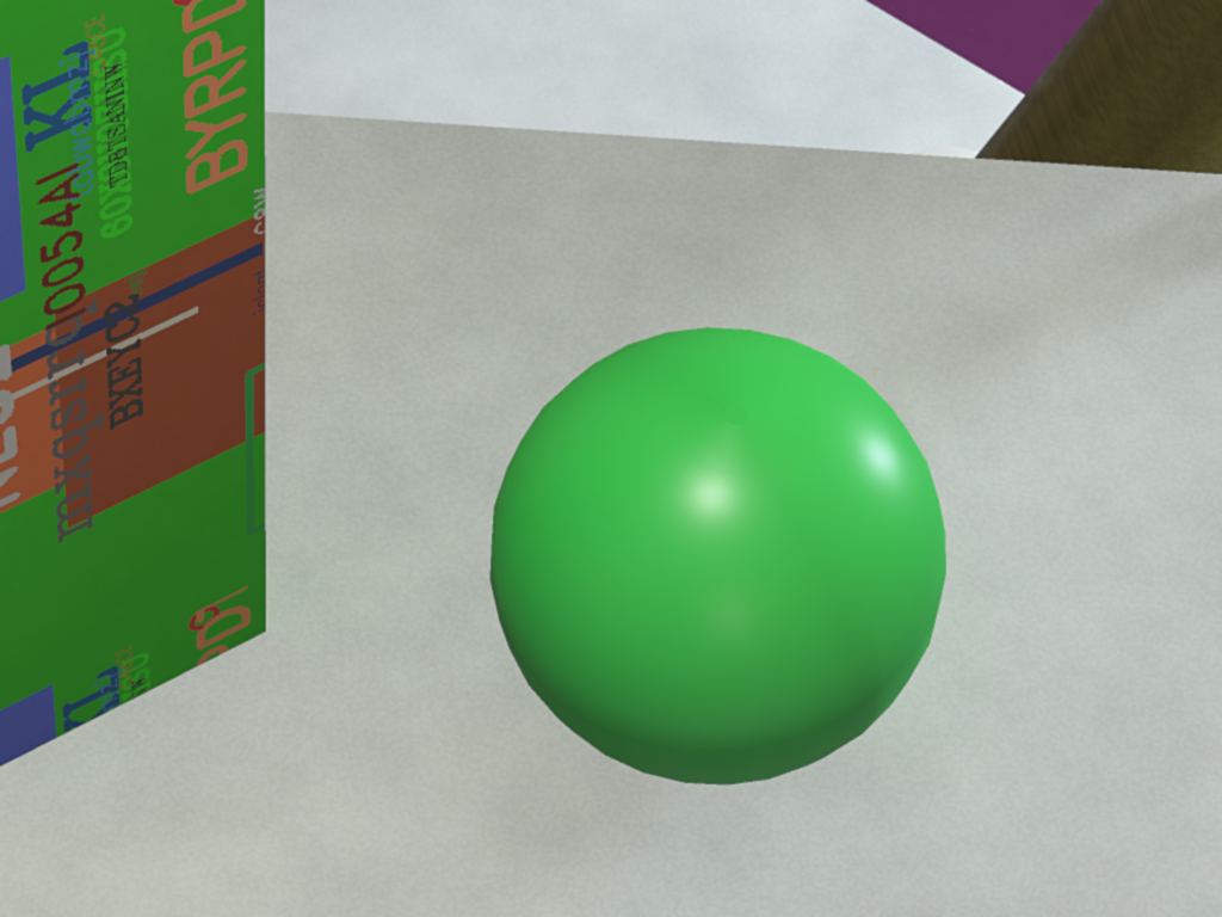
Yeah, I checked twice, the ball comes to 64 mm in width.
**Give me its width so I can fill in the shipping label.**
64 mm.

